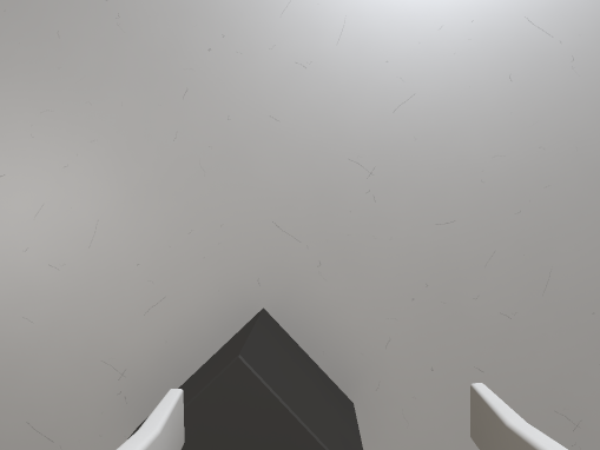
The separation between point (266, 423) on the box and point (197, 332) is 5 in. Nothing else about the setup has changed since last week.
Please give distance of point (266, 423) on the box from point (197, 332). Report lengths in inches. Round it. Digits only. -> 5
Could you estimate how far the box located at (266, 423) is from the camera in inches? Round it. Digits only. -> 9
